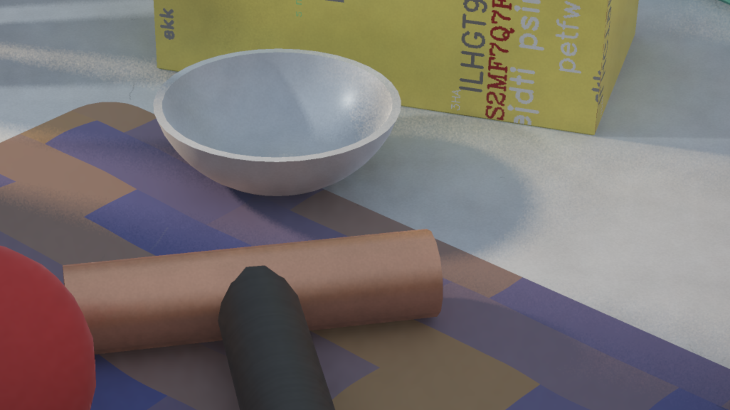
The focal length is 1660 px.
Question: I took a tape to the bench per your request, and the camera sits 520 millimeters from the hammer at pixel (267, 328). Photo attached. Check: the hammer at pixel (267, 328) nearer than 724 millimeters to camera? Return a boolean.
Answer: True

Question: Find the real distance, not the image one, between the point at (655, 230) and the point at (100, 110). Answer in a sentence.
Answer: As the crow flies, the point at (655, 230) to the point at (100, 110) is 240 millimeters.

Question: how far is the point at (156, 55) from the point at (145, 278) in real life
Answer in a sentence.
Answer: A straight line from the point at (145, 278) to the point at (156, 55) would be 218 millimeters long.

